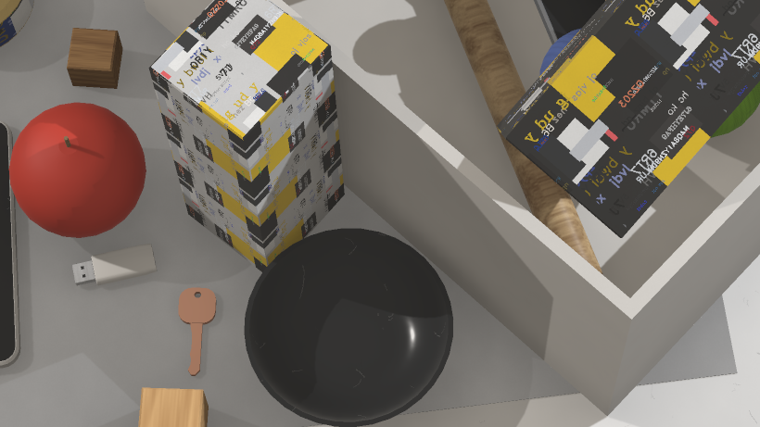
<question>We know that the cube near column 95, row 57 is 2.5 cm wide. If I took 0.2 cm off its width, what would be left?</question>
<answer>2.3 cm.</answer>
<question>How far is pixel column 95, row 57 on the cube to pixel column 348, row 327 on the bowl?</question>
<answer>18.2 cm.</answer>
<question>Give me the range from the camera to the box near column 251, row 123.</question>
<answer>91.1 cm.</answer>
